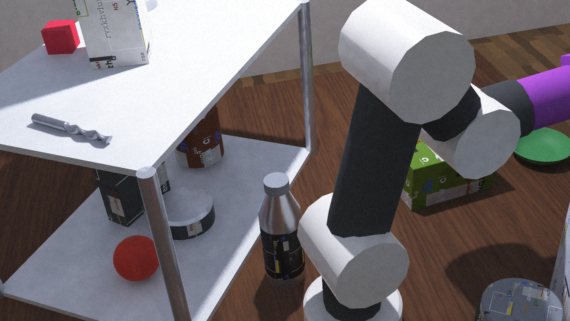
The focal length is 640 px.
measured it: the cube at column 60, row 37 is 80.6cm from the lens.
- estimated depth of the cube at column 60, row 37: 80.6cm
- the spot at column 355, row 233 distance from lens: 65.1cm
